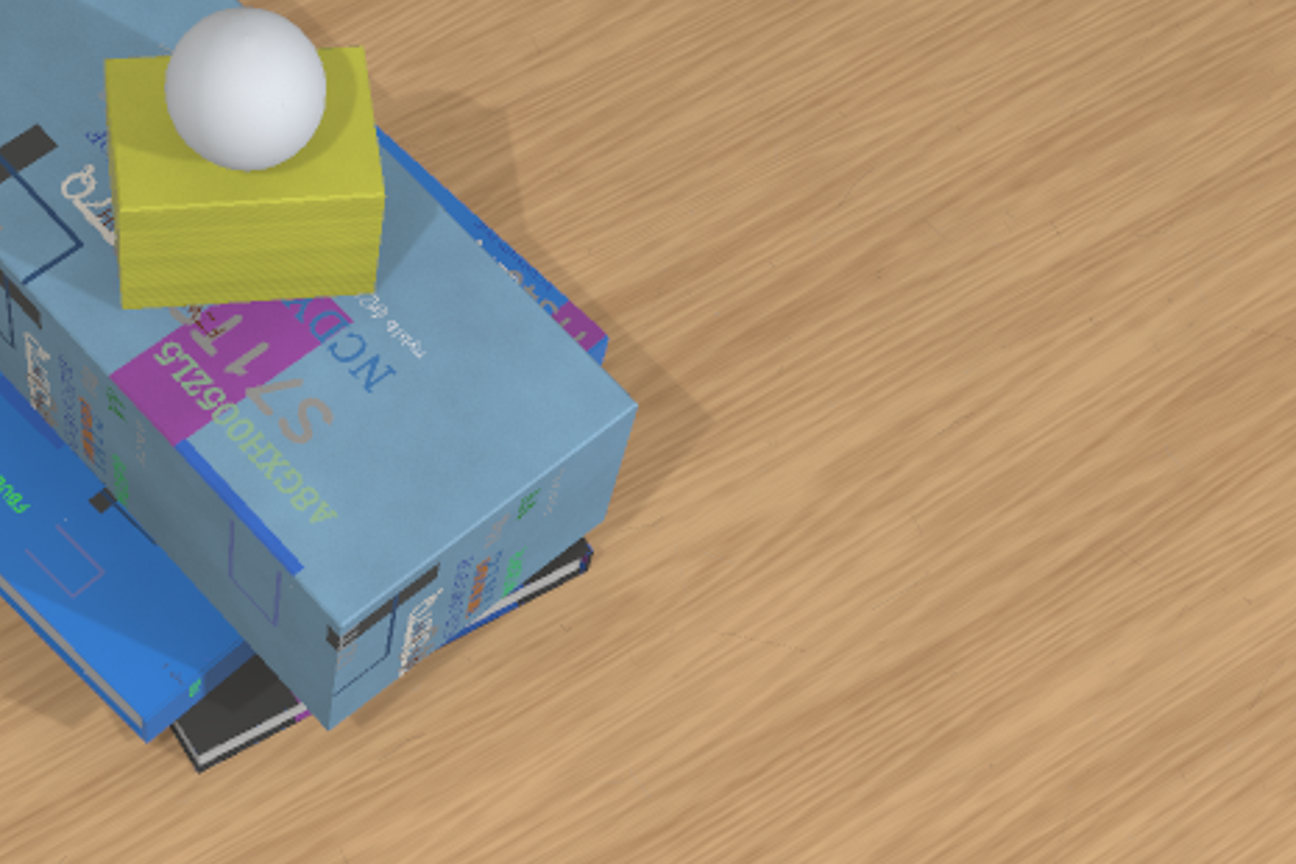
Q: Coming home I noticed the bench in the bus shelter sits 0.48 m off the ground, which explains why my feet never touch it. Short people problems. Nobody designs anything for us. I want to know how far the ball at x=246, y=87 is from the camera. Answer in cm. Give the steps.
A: Actual size: about 4.2 cm
Edge pixels: (165, 87), (324, 87)
Size in pixels = 324 - 165 = 159 px
Focal length: about 2760 px
Depth = focal length * actual size / size in pixels = 2760 * 4.2 / 159 = 72.9 cm
